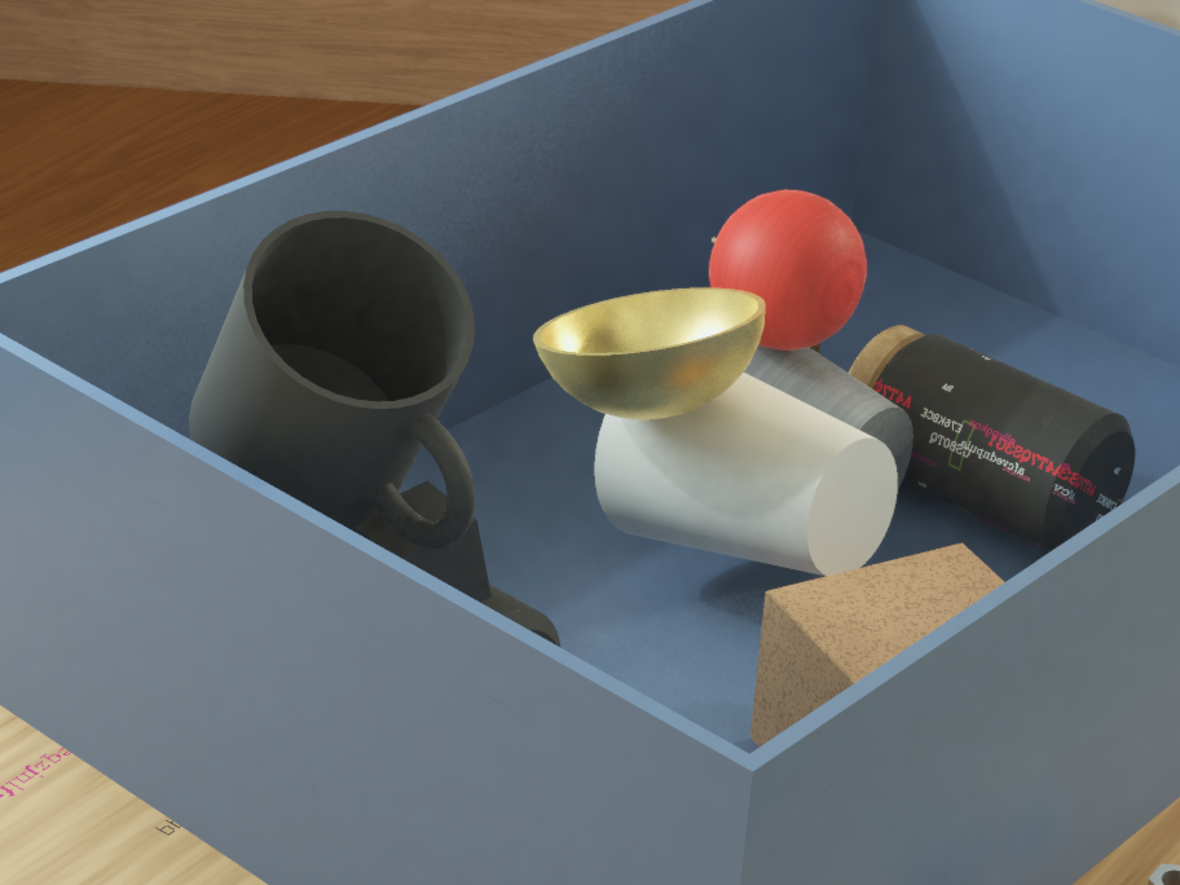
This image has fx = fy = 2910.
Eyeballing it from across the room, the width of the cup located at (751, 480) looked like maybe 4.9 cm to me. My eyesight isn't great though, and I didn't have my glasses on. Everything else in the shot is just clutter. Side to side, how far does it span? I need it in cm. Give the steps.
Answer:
Distance from the camera ≈ 118.9 cm
Edges: (729, 554), (765, 383)
Size in pixels = √((765 − 729)² + (554 − 383)²) = 175 px
Actual size = distance from the camera × size in pixels / focal length = 118.9 × 175 / 2910 = 7.2 cm
